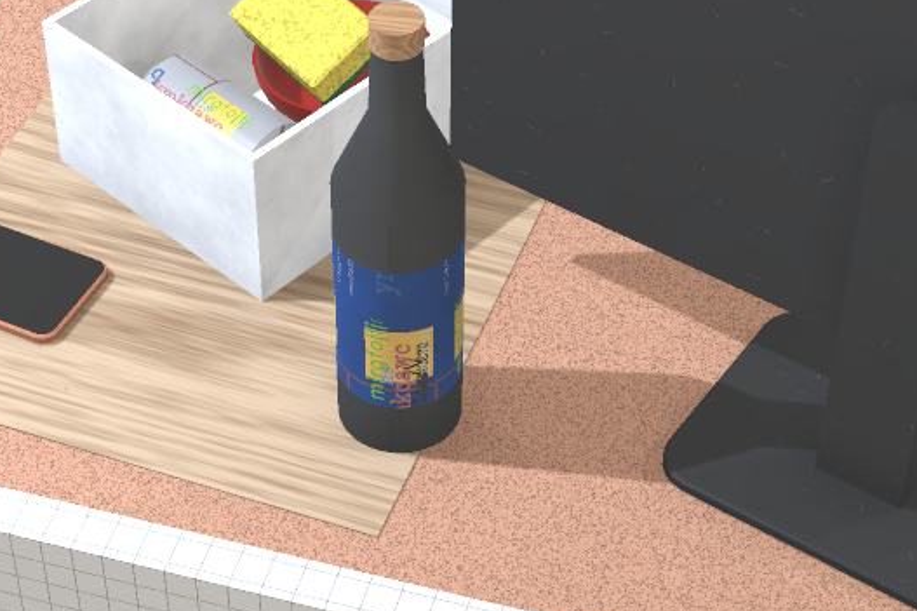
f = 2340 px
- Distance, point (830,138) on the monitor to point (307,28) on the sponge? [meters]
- 0.43m
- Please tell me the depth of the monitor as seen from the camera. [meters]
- 1.27m
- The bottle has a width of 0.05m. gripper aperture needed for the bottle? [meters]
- 0.05m
